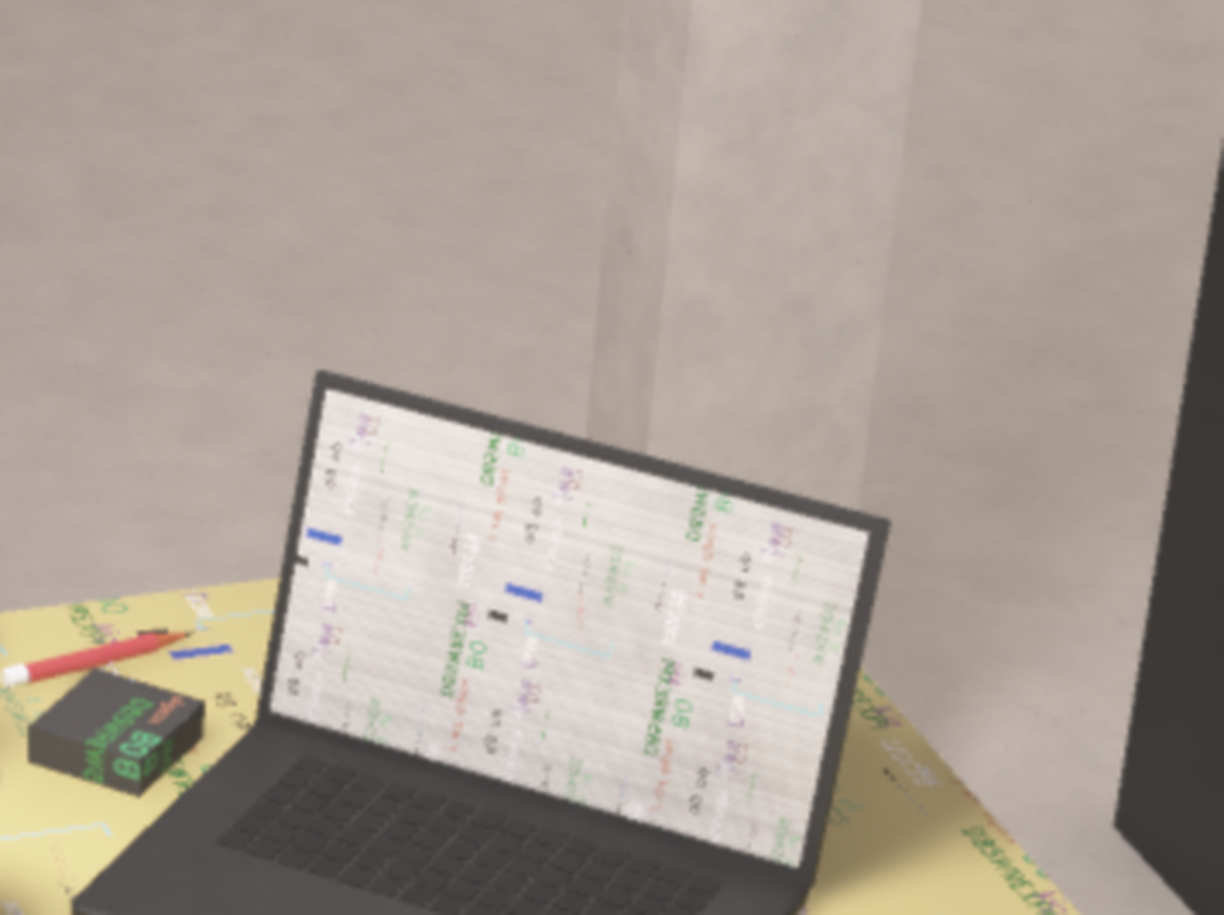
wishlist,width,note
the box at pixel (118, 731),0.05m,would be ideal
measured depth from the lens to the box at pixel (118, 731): 2.73m
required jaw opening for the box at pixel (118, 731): 0.08m
